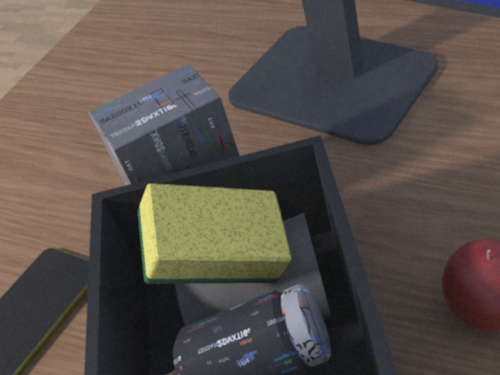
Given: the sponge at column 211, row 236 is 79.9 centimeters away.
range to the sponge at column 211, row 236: 79.9 centimeters
